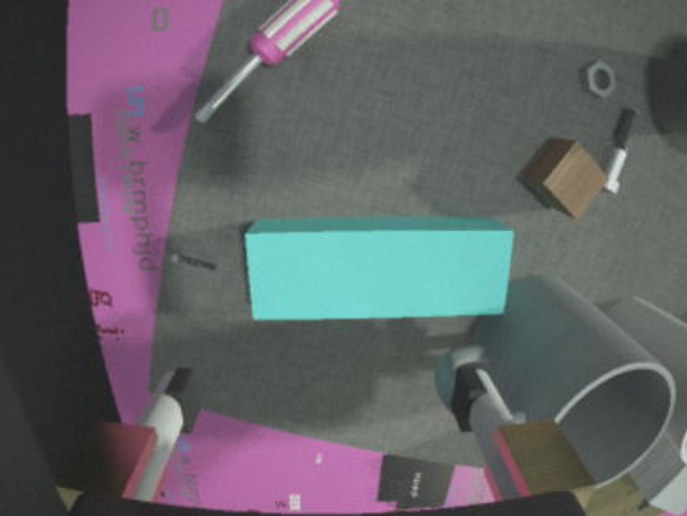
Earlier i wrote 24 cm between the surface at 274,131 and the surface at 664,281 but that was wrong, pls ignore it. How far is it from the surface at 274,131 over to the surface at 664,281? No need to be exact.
Close to 28 cm.

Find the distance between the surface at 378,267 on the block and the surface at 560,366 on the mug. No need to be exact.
About 10 cm apart.

